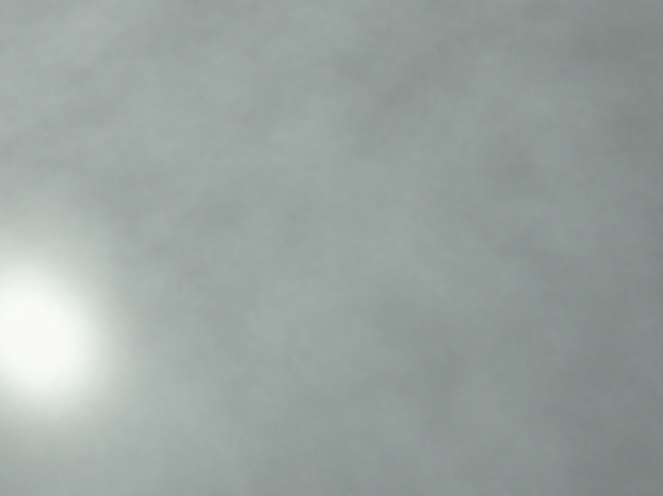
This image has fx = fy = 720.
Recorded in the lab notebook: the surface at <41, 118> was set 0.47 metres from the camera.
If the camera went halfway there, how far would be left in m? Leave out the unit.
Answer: 0.235
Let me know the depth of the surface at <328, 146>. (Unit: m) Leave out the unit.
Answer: 0.443
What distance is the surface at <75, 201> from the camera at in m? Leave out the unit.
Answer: 0.428
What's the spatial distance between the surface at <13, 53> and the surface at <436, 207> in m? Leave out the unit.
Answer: 0.319
